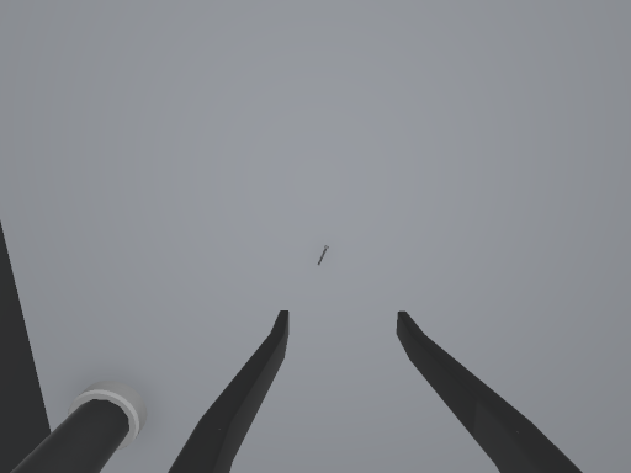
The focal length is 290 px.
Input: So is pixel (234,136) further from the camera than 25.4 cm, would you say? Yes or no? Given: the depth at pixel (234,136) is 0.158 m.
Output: No.
